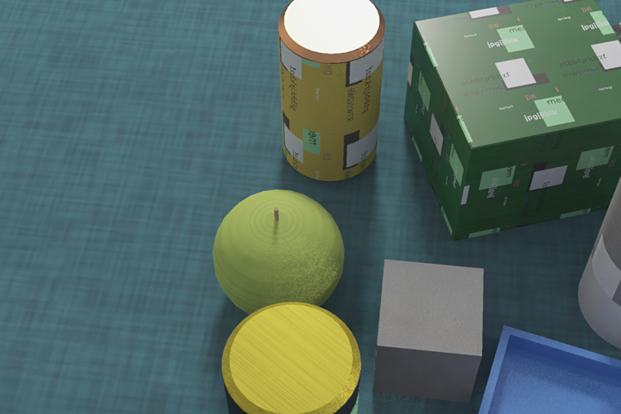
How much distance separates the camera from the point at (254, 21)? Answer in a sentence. The range from the camera to the point at (254, 21) is 783 millimeters.
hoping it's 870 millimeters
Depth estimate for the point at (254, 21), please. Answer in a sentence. Along the camera's viewing axis, the point at (254, 21) is 783 millimeters out.
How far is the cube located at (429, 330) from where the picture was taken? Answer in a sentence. Seen from the camera, the cube located at (429, 330) lies at a depth of 550 millimeters.
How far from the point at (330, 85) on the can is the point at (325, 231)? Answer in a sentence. A string stretched from the point at (330, 85) on the can to the point at (325, 231) would measure 92 millimeters.
